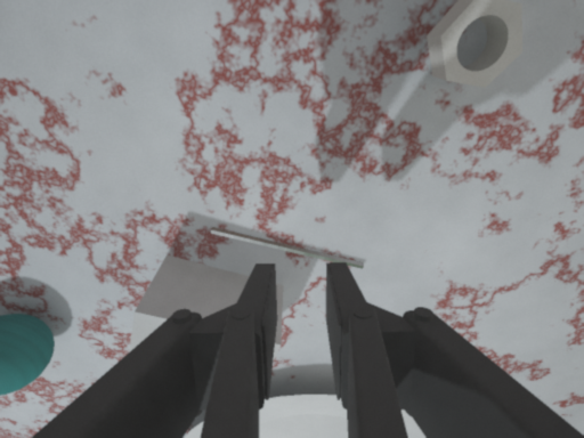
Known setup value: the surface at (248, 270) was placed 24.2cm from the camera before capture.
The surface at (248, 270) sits 24.2cm from the camera.
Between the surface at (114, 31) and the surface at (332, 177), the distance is 14.1cm.
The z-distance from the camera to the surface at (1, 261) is 23.8cm.
